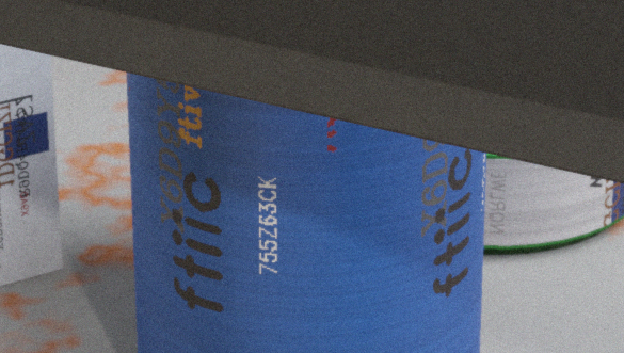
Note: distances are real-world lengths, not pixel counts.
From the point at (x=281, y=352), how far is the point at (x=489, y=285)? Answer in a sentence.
As the crow flies, the point at (x=281, y=352) to the point at (x=489, y=285) is 0.104 metres.
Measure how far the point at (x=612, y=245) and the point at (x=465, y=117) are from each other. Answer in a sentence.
The straight-line distance between the point at (x=612, y=245) and the point at (x=465, y=117) is 0.241 metres.
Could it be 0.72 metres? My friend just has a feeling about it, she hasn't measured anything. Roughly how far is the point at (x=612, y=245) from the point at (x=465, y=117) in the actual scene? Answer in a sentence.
Between the point at (x=612, y=245) and the point at (x=465, y=117), the distance is 0.241 metres.
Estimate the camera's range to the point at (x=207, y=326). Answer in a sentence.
The range from the camera to the point at (x=207, y=326) is 0.514 metres.
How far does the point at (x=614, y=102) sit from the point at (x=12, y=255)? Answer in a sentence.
As the crow flies, the point at (x=12, y=255) to the point at (x=614, y=102) is 0.26 metres.
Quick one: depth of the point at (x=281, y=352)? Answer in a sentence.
Relative to the camera, the point at (x=281, y=352) sits at a depth of 0.51 metres.
